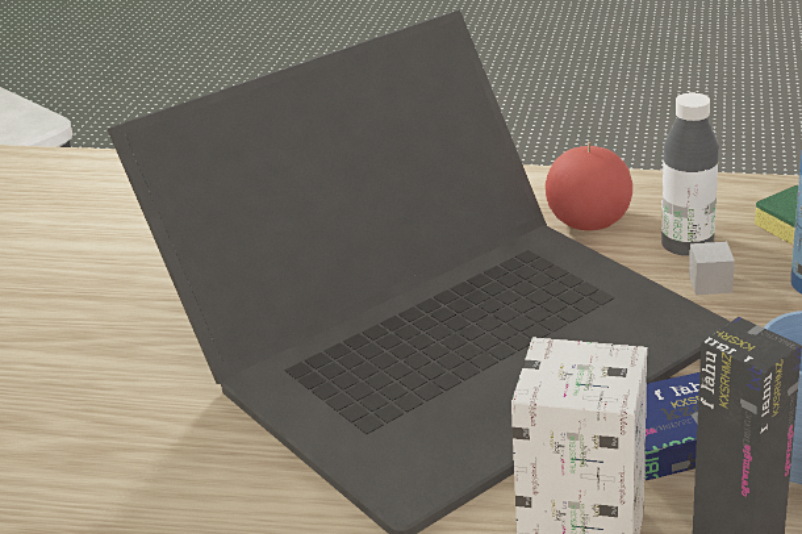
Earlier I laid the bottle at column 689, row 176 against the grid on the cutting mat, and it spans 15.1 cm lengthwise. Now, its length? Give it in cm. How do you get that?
True size ~ 15.1 cm (from the question)
So the length is 15.1 cm.
